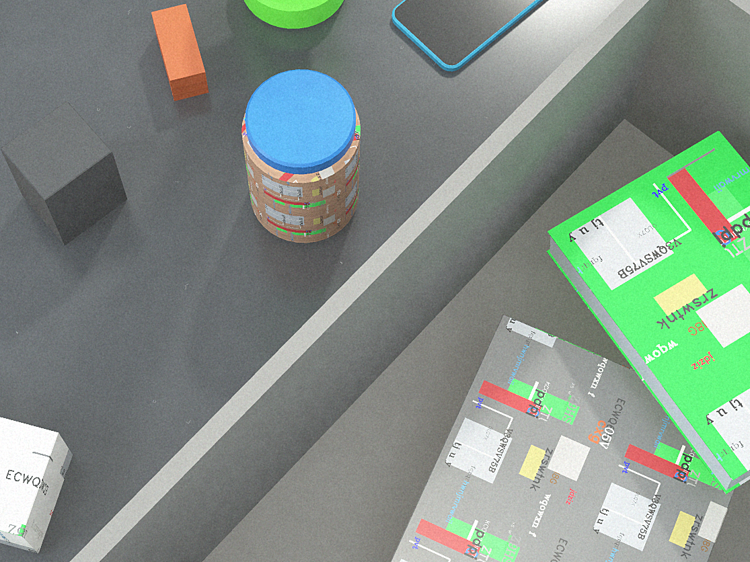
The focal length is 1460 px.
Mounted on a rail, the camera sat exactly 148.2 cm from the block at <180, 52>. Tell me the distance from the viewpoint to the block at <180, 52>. 148.2 cm.
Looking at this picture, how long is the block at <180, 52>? Approx. 9.4 cm.
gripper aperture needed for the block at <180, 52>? Approx. 3.8 cm.
